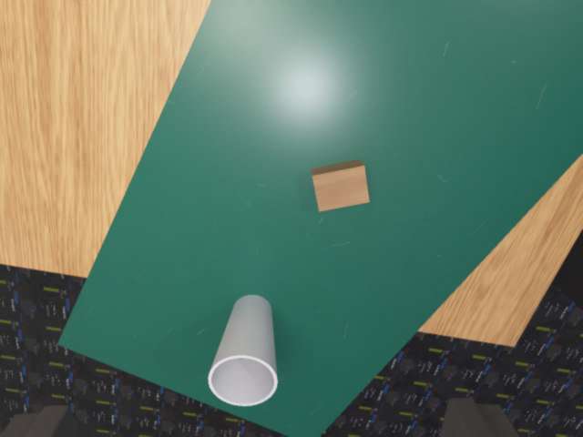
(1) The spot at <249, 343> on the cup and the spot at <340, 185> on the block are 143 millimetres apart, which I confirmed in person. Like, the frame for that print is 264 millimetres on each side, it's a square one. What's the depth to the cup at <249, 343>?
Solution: roughly 303 millimetres
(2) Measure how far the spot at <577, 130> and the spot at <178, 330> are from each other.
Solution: roughly 394 millimetres
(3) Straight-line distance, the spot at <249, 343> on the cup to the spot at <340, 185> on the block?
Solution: 143 millimetres
